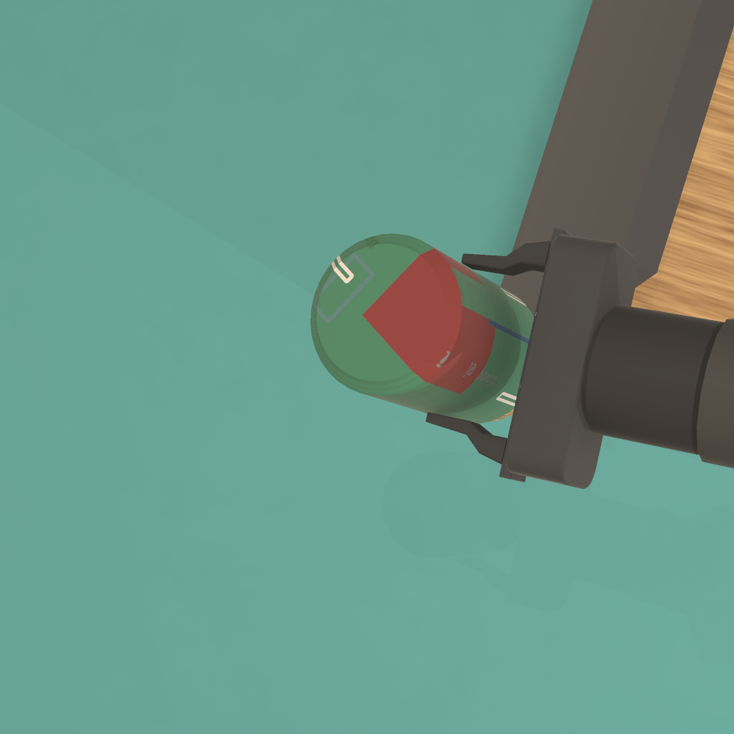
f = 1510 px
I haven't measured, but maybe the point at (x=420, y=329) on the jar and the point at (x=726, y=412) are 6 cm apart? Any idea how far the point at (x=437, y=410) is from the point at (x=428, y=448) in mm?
951 millimeters
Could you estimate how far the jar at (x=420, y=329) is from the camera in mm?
667 millimeters
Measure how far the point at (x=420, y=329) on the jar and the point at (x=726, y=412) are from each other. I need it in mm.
136 millimeters
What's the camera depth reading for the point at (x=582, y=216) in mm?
1043 millimeters
